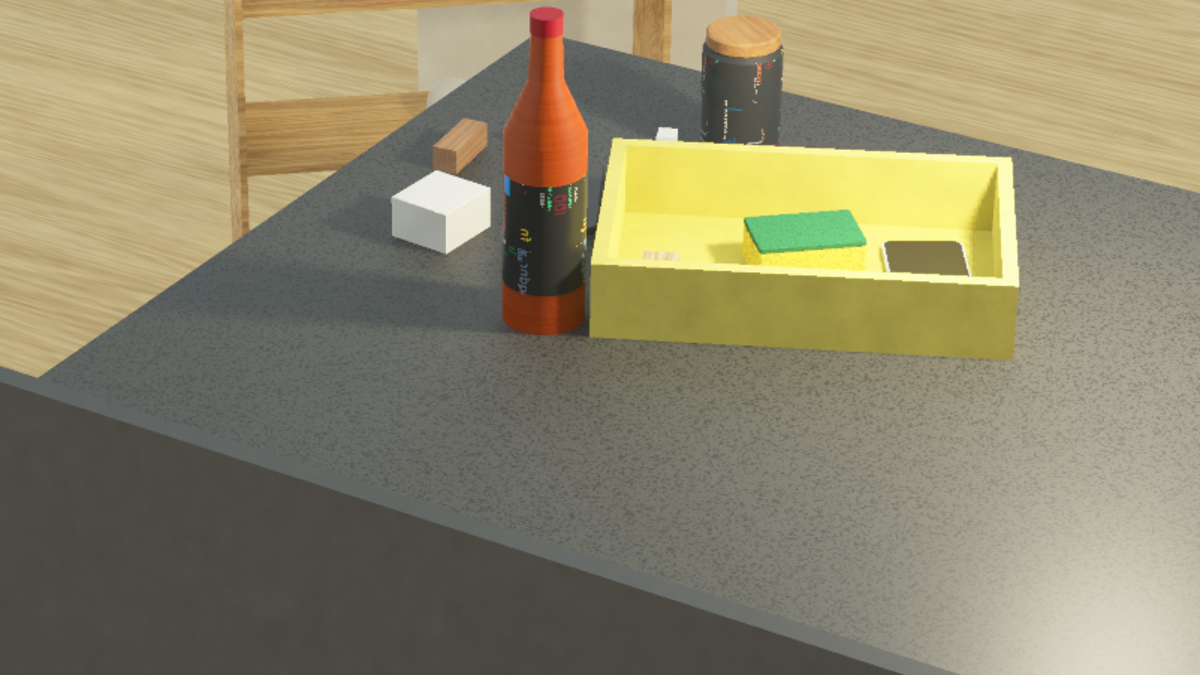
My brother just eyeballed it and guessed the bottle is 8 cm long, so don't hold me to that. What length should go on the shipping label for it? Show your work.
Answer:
Depth: about 305.5 cm
Endpoints: (545, 6), (545, 334)
Size in pixels = 334 - 6 = 328 px
Focal length: about 3440 px
Actual size = depth * size in pixels / focal length = 305.5 * 328 / 3440 = 29.1 cm
